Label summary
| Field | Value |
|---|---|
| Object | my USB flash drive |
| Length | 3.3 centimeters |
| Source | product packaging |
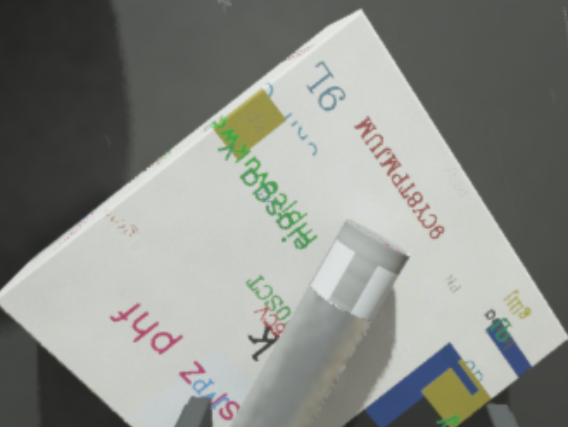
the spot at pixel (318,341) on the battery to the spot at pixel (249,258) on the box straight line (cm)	3
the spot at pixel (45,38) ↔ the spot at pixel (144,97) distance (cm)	3
